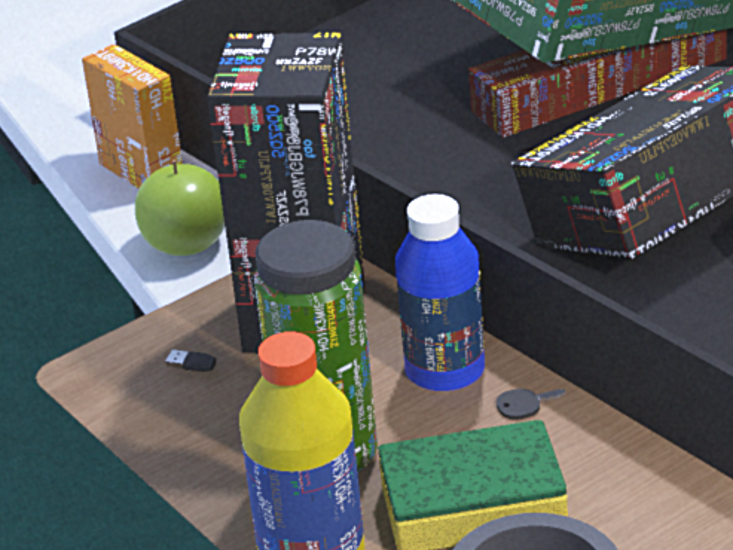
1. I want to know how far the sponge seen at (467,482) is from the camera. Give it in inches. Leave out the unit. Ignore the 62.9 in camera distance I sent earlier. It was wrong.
49.9
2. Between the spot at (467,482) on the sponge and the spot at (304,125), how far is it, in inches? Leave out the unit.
9.2
